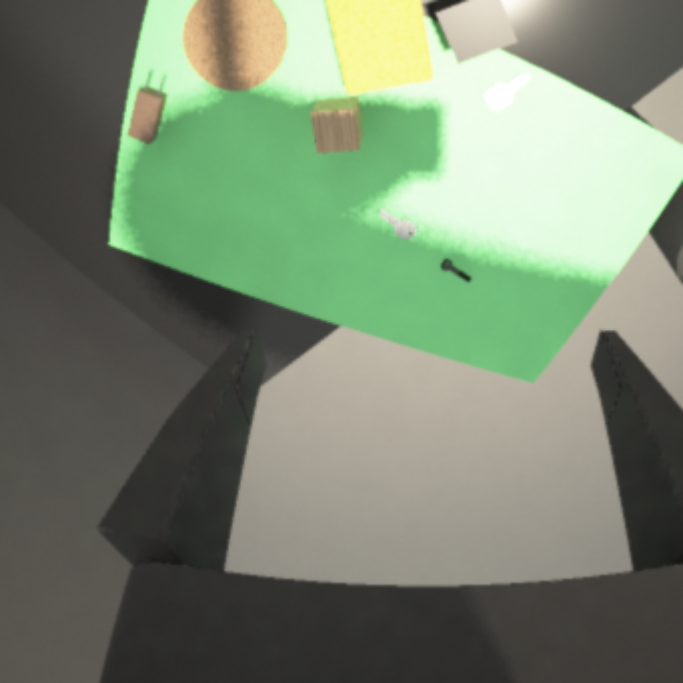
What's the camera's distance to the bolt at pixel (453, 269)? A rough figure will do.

47 cm

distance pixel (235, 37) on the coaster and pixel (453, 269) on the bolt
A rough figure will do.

27 cm

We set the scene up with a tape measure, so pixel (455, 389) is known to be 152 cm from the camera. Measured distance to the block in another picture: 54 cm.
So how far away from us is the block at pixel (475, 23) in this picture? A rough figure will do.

29 cm

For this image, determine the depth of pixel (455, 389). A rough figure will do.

152 cm

